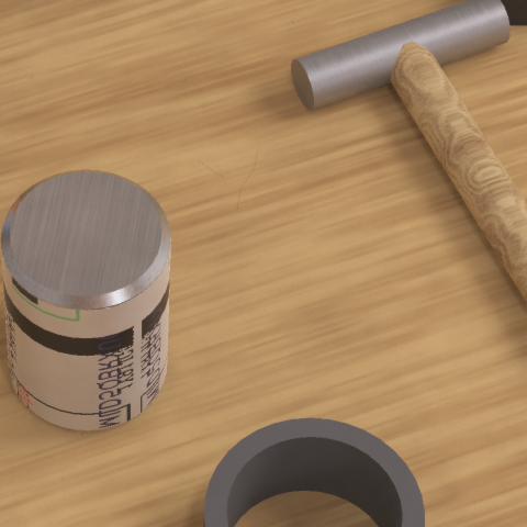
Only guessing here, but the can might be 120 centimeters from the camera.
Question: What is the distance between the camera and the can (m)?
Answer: 1.13 m

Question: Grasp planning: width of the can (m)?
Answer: 0.073 m

